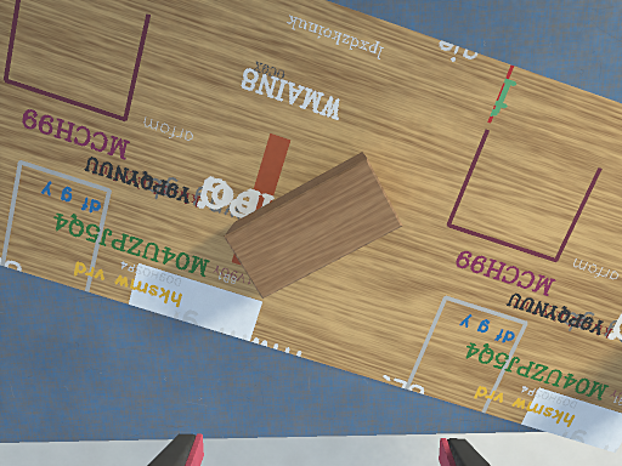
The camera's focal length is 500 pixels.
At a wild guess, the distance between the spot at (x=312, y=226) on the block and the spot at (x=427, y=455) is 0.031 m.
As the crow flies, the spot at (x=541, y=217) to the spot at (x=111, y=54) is 0.323 m.
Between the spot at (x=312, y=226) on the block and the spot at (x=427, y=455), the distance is 1.087 m.
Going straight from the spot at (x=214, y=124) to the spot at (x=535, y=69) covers 0.222 m.
